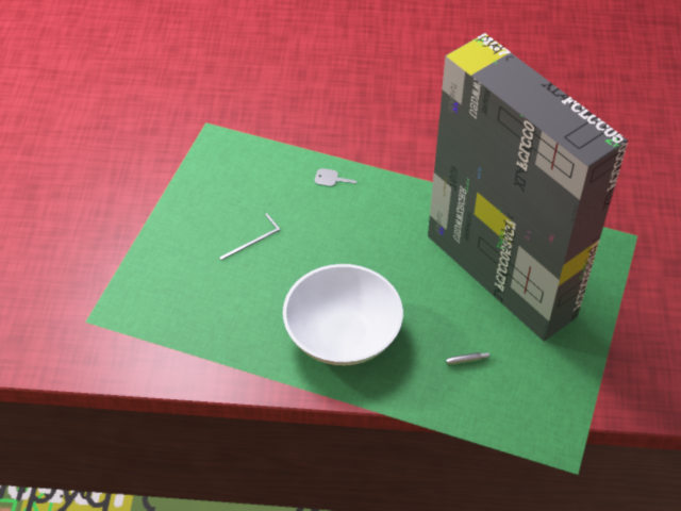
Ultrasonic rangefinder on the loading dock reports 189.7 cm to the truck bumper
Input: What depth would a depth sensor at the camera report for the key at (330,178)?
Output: Looks like 142 cm.
